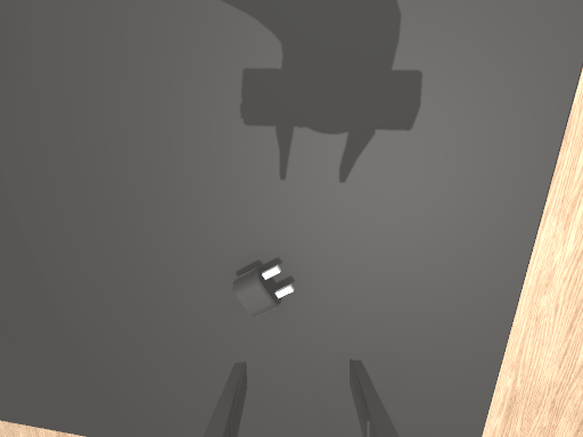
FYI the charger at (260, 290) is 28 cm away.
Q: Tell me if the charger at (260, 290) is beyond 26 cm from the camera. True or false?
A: True
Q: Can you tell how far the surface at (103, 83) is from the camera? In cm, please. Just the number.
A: 26.8
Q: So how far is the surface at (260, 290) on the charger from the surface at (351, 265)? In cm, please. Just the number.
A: 7
